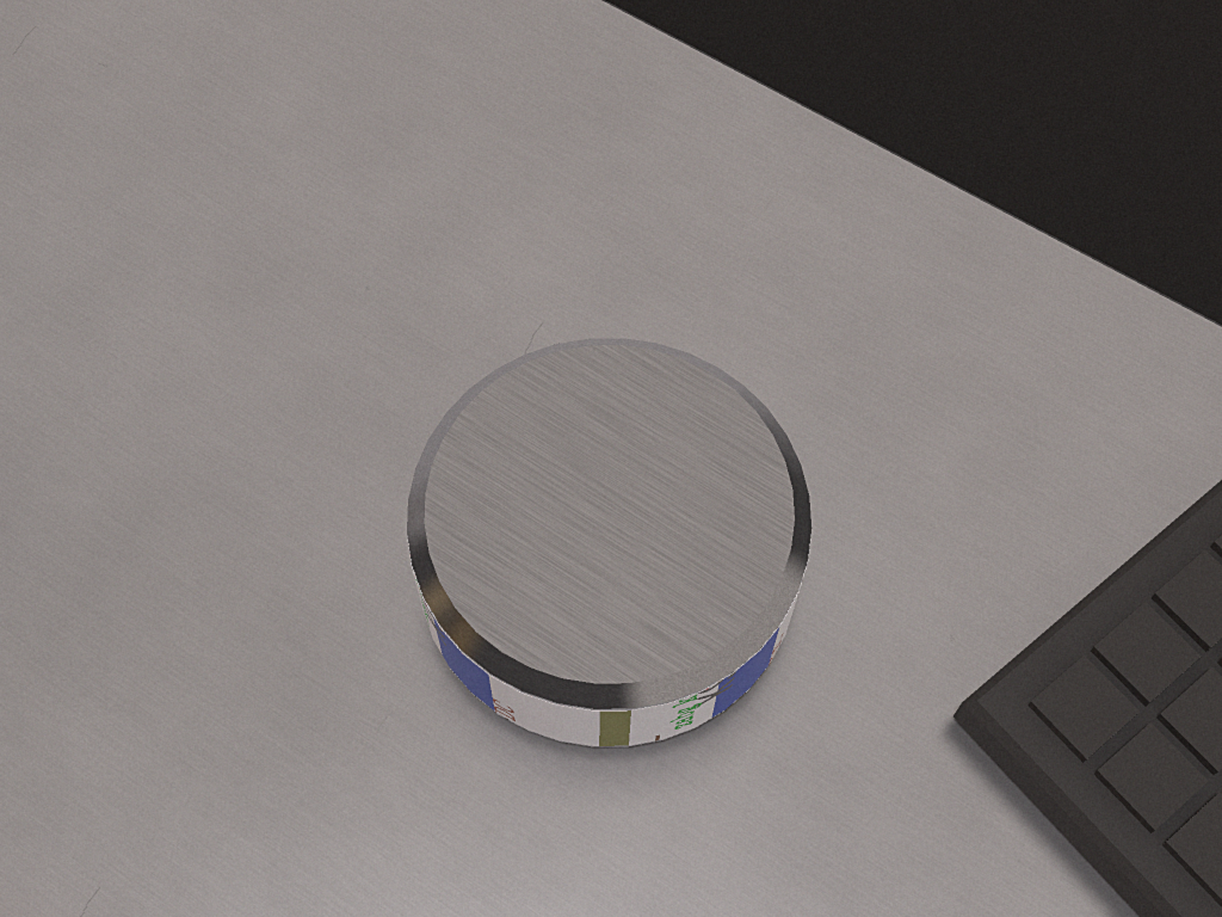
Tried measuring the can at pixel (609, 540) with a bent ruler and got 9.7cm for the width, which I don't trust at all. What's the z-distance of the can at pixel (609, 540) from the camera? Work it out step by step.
Real size: about 8.3 cm
Edges: (408, 542), (809, 542)
Apparent size = 809 - 408 = 401 px
Focal length: about 1700 px
Depth = focal length * real size / apparent size = 1700 * 8.3 / 401 = 35.2 cm
